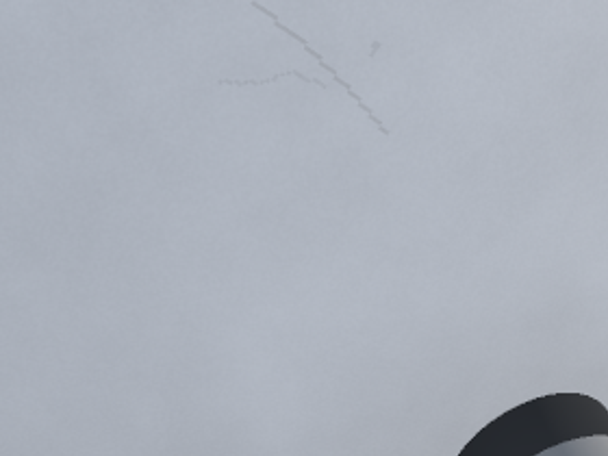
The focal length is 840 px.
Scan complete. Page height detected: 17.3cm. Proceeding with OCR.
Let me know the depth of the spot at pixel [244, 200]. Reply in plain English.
That's 14.2cm.
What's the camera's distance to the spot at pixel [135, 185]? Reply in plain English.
Estimated at 13.6cm.
